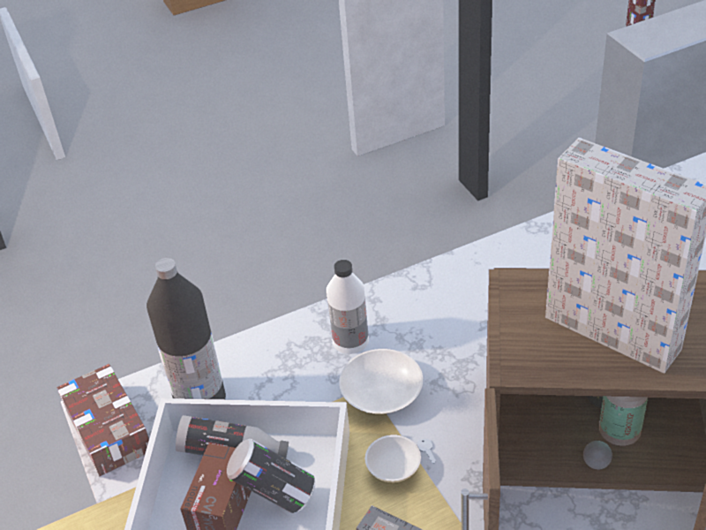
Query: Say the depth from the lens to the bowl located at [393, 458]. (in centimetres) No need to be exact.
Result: ~167cm.
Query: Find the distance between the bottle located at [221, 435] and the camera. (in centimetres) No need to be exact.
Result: ~165cm.
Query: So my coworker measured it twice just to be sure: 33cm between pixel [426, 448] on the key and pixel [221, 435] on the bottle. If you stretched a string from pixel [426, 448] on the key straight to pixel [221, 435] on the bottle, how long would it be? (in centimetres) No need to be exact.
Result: 33cm.
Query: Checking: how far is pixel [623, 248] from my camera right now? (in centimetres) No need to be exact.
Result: ~139cm.
